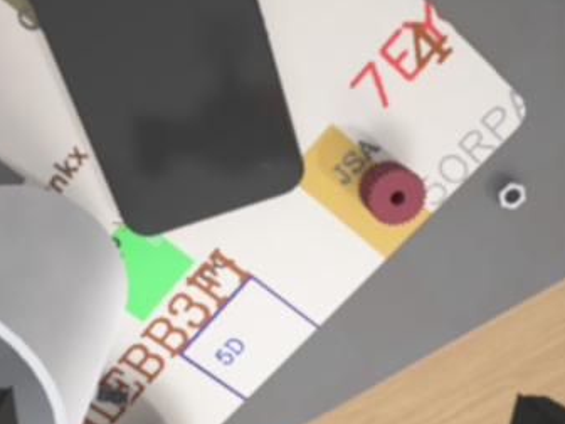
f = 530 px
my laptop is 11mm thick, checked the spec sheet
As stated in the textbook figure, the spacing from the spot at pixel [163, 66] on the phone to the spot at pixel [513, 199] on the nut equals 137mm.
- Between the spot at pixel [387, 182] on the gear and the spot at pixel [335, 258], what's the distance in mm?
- 40 mm.
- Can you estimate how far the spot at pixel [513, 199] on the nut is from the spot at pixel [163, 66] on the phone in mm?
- 137 mm.
